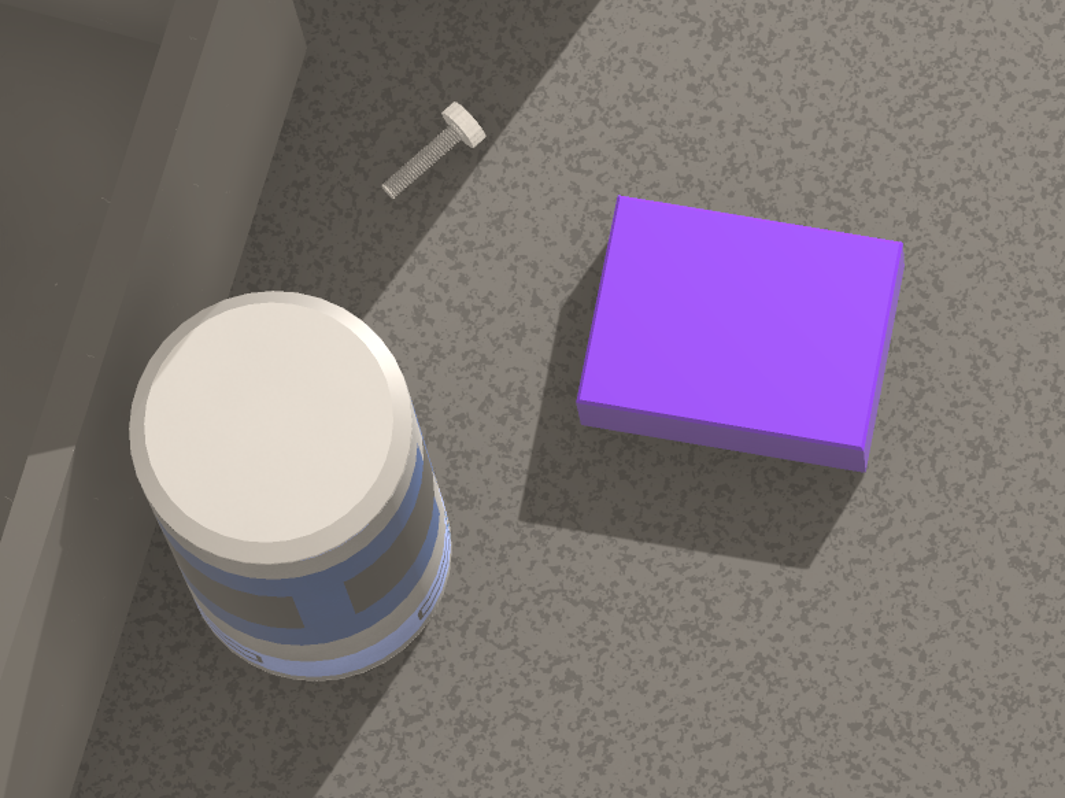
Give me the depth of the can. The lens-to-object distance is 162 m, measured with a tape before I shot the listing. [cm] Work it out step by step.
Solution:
162 m can't be right, so I'll go by the picture.
True span ≈ 6.4 cm
Endpoints: (169, 544), (418, 428)
Span in the image = √((418 - 169)² + (544 - 428)²) = 275 px
Focal length ≈ 6960 px
Distance from the camera = focal length · true span / span in the image = 6960 · 6.4 / 275 = 162.0 cm
